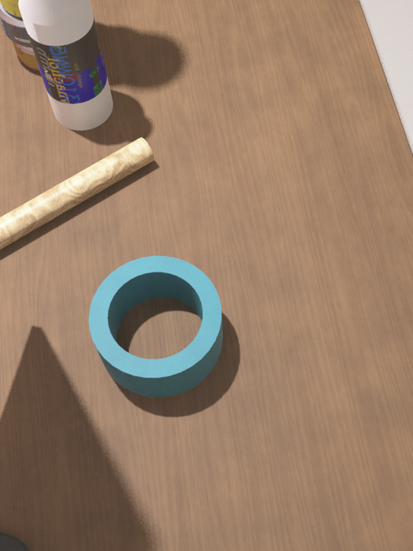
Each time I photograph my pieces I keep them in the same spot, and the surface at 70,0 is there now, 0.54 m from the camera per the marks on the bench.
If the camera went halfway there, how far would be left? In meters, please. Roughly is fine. That would be 0.27 m.
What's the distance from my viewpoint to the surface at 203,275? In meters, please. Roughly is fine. That's 0.54 m.
